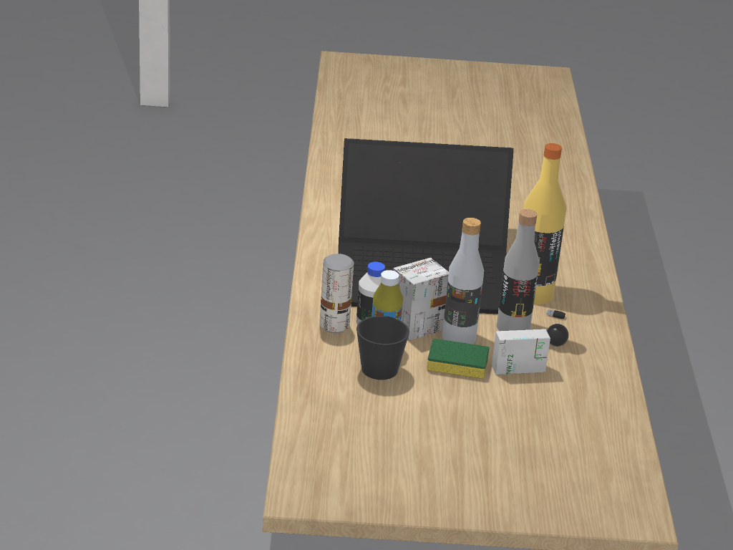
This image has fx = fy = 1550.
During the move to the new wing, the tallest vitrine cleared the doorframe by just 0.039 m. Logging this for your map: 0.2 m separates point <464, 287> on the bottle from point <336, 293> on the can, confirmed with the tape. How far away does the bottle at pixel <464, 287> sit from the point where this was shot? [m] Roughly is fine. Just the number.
2.4
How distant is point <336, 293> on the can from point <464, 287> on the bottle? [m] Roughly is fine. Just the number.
0.2
